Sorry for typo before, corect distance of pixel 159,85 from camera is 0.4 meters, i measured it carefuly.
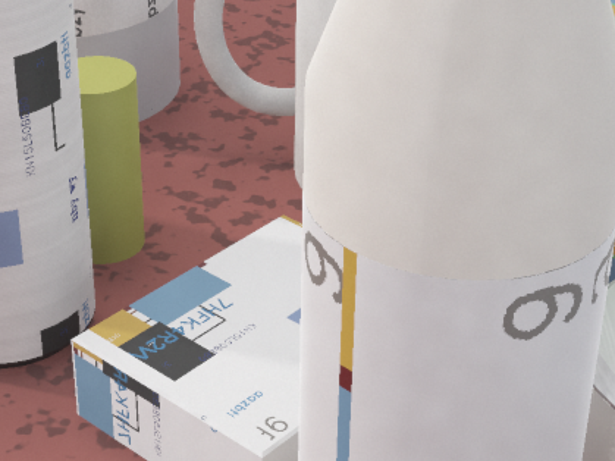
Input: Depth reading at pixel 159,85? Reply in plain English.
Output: The range from the camera to pixel 159,85 is 0.4 meters.
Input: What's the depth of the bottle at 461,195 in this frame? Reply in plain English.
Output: Seen from the camera, the bottle at 461,195 lies at a depth of 0.18 meters.
